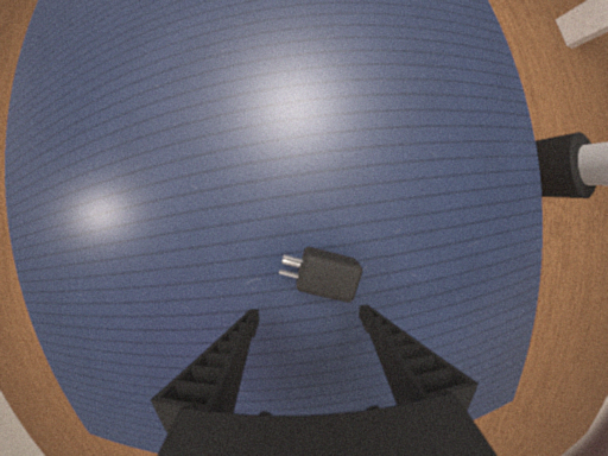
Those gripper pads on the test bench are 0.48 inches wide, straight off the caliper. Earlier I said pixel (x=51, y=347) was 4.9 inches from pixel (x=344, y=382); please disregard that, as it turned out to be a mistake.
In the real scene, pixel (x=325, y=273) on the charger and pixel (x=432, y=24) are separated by 11 inches, point to point.
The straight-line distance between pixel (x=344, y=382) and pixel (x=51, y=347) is 16.5 inches.
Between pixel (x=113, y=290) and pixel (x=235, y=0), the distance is 13 inches.
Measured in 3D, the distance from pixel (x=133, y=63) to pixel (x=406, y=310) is 14.8 inches.
